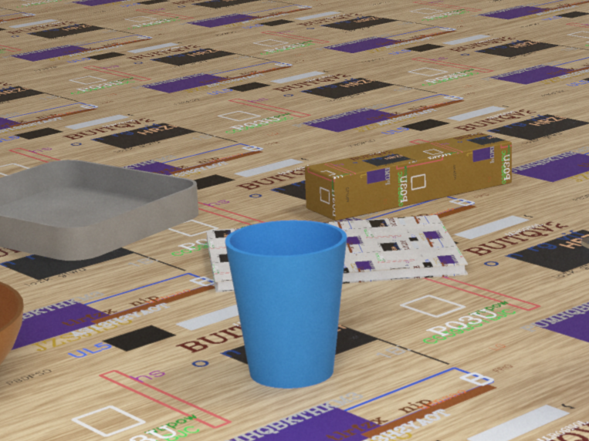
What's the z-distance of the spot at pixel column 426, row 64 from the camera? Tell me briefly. Estimated at 206.2 centimeters.
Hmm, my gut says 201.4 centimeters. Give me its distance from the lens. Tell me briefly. Estimated at 206.2 centimeters.
